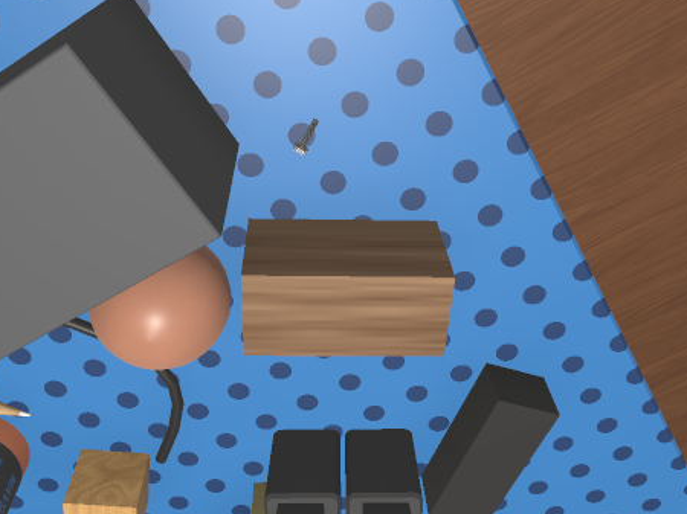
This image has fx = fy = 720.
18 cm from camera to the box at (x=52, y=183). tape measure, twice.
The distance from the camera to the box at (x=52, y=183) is 18 cm.
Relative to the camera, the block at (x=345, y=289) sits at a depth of 23 cm.
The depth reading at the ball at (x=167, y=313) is 23 cm.
